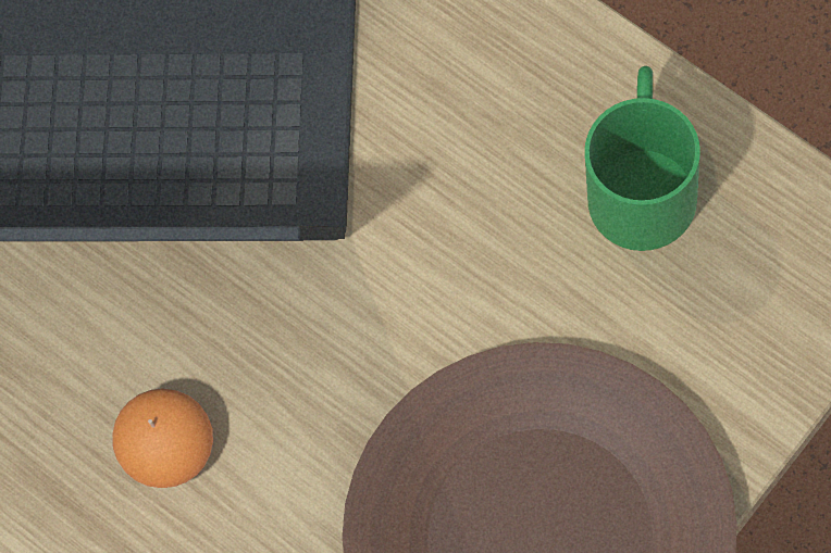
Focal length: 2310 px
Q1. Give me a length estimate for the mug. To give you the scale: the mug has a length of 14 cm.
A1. It's 14 cm long.

